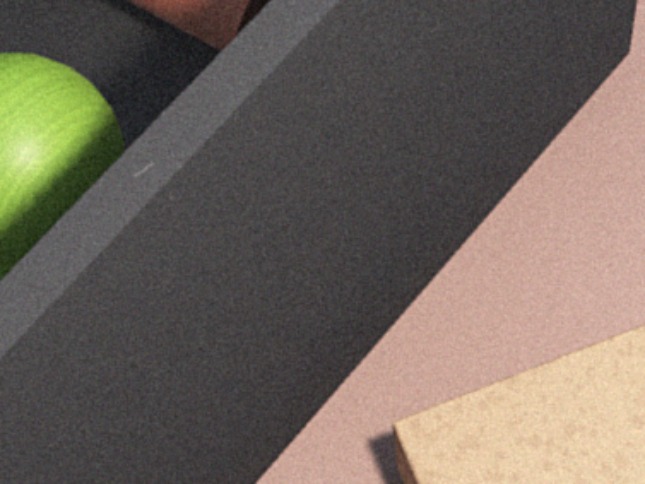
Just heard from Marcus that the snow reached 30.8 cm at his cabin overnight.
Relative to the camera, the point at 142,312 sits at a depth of 48.2 cm.
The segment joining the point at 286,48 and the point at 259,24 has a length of 0.9 cm.
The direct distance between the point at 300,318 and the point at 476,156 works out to 9 cm.
